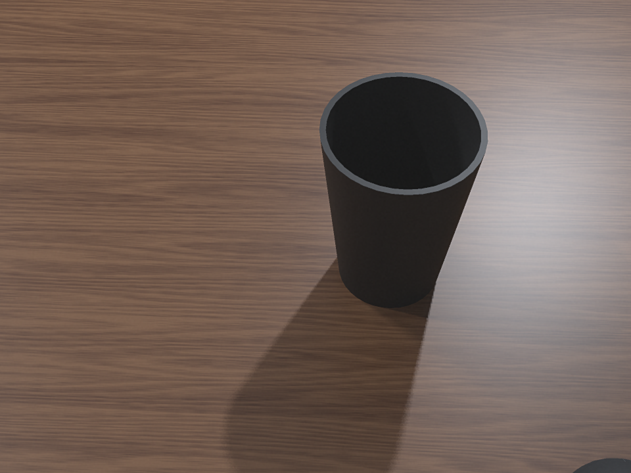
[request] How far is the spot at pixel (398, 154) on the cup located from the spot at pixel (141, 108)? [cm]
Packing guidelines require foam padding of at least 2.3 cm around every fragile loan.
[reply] My estimate is 18.4 cm.
